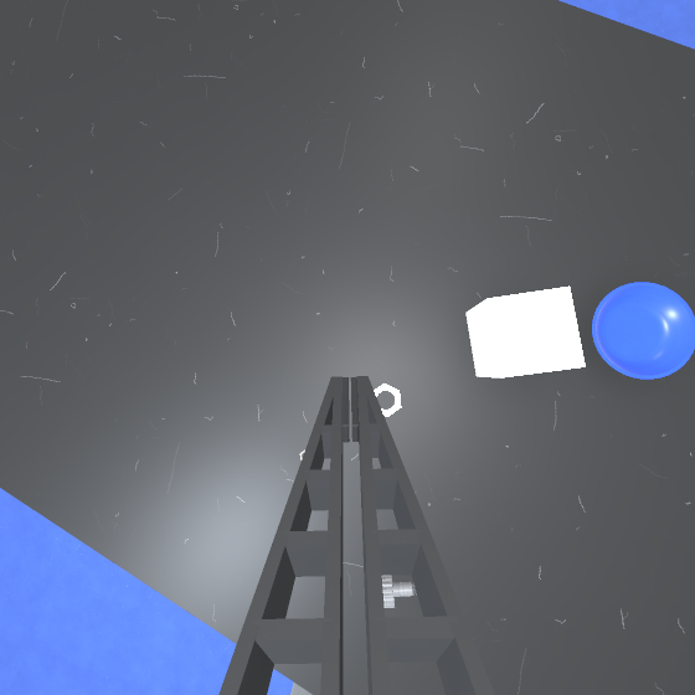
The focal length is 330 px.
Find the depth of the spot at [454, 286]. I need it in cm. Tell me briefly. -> 30.7cm, roughly.
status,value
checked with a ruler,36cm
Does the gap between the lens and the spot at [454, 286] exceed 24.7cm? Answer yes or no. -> yes
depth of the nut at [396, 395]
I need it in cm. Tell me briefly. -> 34.1cm.
